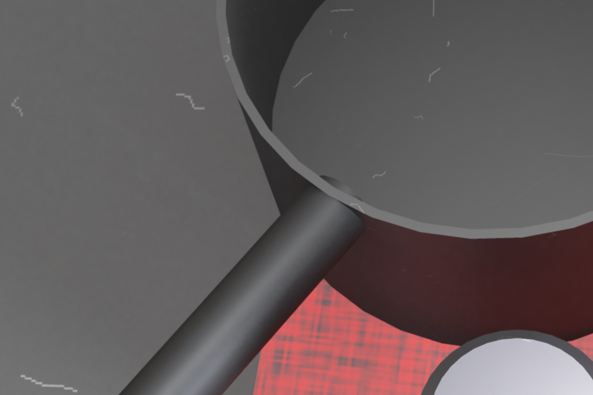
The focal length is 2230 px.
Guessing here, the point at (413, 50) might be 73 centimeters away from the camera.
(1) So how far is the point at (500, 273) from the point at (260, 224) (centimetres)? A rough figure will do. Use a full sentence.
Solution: The segment joining the point at (500, 273) and the point at (260, 224) has a length of 12 centimeters.
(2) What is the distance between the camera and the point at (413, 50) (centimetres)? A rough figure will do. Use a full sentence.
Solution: The z-distance from the camera to the point at (413, 50) is 78 centimeters.
